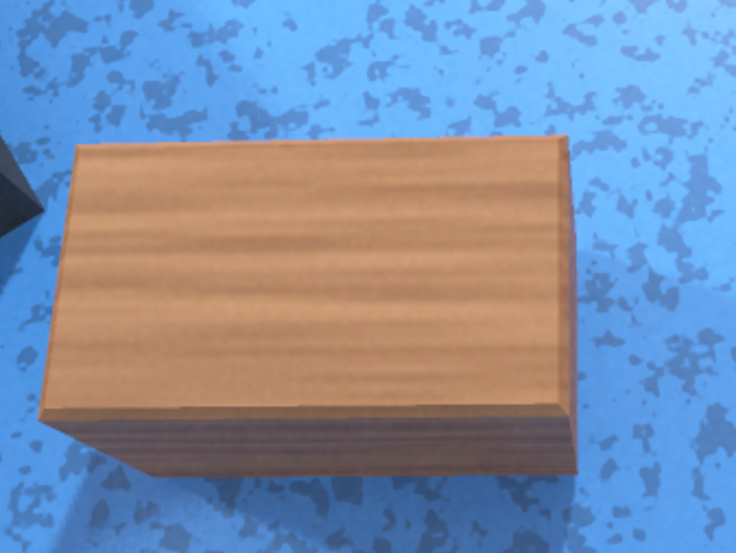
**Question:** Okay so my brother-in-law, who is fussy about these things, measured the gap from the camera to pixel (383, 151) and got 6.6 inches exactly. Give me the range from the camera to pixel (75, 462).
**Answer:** 8.3 inches.

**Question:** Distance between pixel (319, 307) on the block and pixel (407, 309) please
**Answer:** 0.4 inches.

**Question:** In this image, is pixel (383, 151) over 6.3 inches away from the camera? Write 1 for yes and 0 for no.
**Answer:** 1

